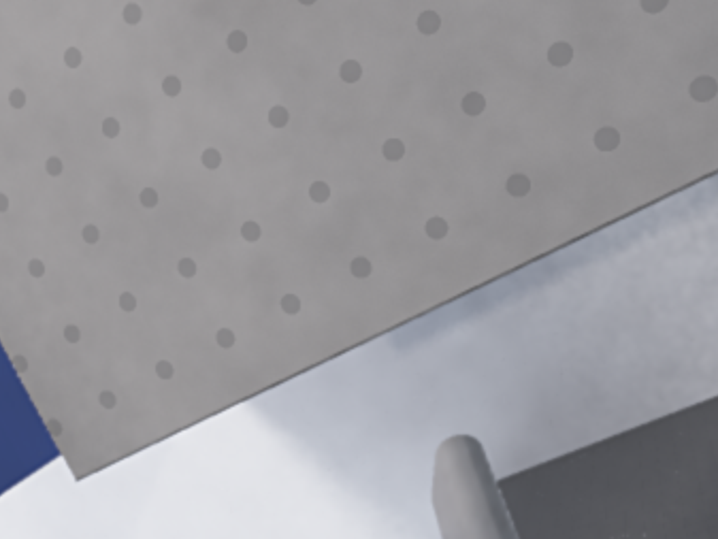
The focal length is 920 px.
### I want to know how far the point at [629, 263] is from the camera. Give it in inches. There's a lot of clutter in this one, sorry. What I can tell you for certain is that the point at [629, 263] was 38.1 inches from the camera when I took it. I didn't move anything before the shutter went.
38.1 inches

